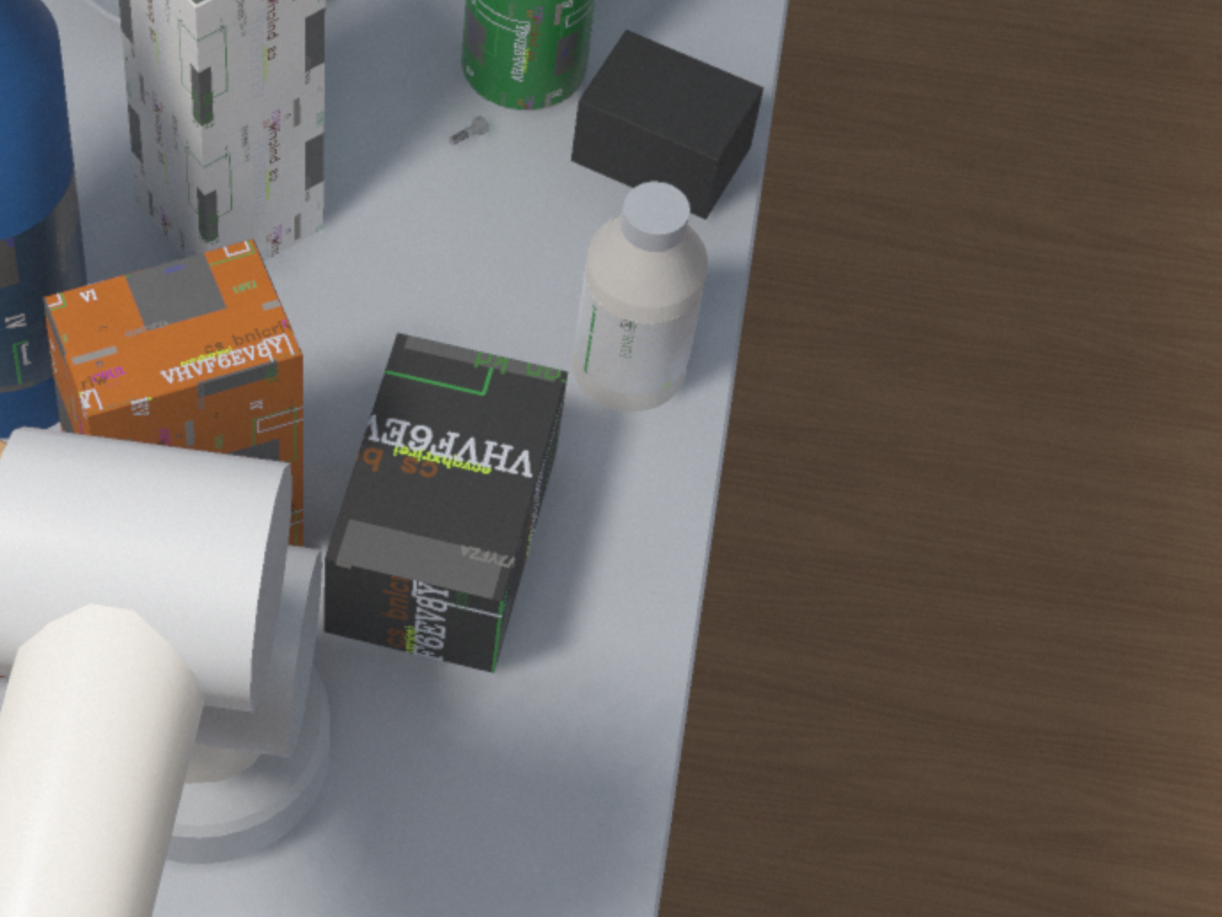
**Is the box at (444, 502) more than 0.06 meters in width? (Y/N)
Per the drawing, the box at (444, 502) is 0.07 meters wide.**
Y

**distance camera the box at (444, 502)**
1.04 meters

